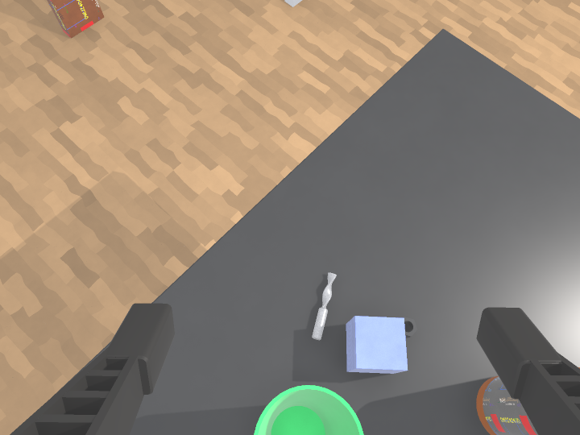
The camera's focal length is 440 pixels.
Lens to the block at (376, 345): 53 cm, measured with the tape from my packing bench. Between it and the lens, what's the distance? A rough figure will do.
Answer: 53 cm.
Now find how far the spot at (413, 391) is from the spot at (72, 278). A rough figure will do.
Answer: 135 cm.
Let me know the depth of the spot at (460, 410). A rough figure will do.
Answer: 57 cm.
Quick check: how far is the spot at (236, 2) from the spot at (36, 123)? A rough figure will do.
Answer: 107 cm.
